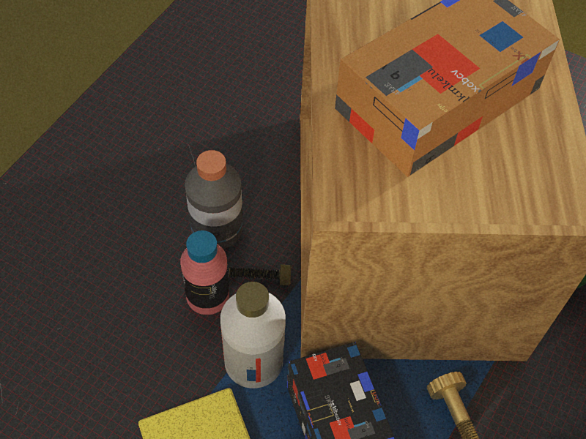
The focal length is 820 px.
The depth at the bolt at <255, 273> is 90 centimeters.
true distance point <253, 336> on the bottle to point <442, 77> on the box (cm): 29
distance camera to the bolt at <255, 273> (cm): 90
